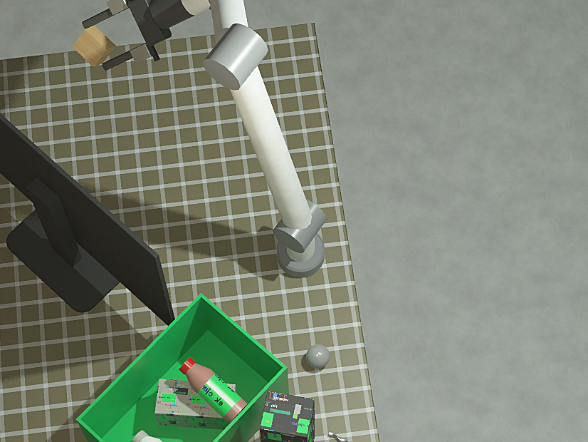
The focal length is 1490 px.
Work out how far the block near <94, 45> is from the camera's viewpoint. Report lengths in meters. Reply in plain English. It's 2.51m away.
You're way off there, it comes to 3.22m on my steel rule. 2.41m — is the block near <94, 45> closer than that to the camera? No
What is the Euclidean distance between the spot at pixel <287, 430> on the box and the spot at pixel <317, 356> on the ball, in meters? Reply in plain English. It comes to 0.35m.
